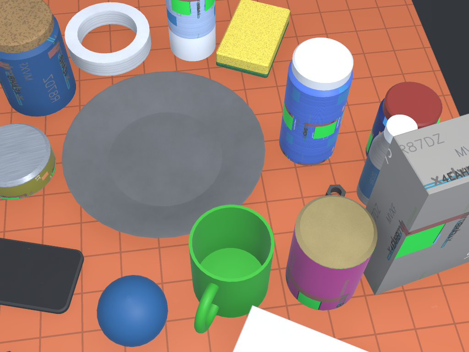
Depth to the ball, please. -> 22.3 in
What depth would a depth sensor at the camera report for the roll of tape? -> 30.8 in
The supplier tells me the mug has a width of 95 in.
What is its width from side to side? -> That 95 in doesn't fit this picture. I'd estimate 2.9 in.
